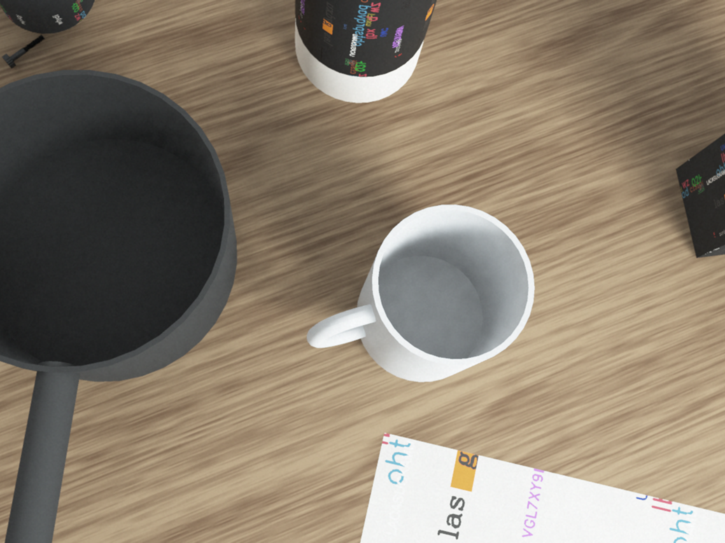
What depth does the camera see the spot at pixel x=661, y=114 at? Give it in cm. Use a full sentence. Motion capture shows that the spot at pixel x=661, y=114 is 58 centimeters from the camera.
The spot at pixel x=661, y=114 has a depth from the camera of 58 cm.
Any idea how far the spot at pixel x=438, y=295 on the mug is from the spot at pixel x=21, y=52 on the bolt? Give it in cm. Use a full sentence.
The straight-line distance between the spot at pixel x=438, y=295 on the mug and the spot at pixel x=21, y=52 on the bolt is 32.5 cm.
